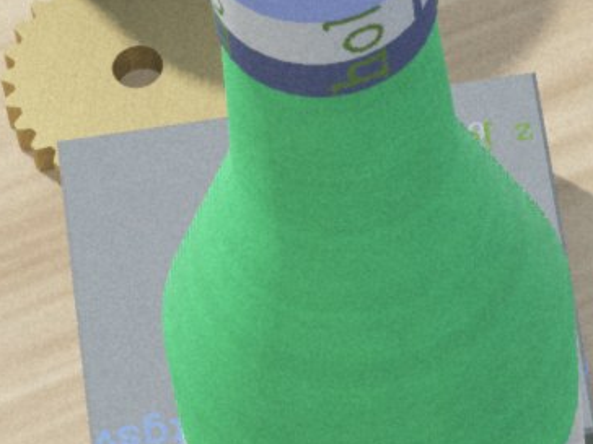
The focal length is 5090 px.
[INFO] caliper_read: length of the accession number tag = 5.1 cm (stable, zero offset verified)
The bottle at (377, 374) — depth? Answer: Depth: 71.2 cm.
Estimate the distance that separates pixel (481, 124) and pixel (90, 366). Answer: About 8.1 cm.
